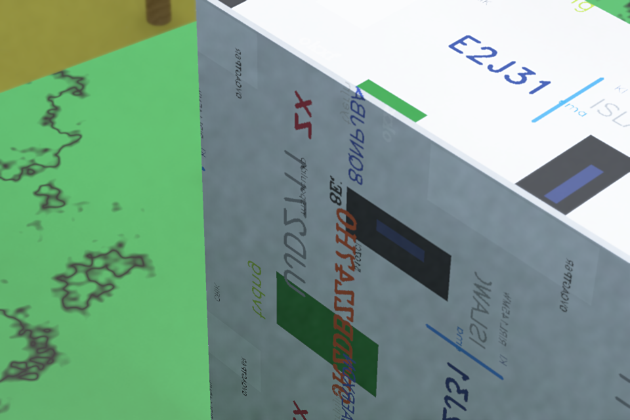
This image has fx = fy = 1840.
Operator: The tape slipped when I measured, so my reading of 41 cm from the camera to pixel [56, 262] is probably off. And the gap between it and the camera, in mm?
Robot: 636
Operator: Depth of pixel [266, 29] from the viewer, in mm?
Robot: 363
